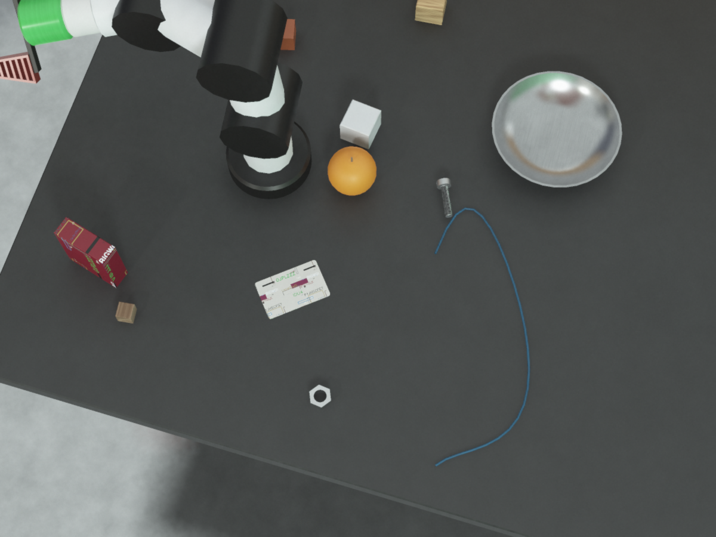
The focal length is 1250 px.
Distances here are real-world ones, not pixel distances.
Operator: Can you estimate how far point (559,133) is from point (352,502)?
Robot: It comes to 86 cm.
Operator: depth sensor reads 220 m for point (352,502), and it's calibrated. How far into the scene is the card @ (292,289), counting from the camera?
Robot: Close to 164 cm.
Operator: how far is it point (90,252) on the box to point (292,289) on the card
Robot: That's roughly 26 cm.
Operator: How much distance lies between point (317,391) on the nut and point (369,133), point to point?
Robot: Approximately 35 cm.
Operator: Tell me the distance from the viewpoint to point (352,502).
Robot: 220 m can't be right. It looks like about 225 cm.
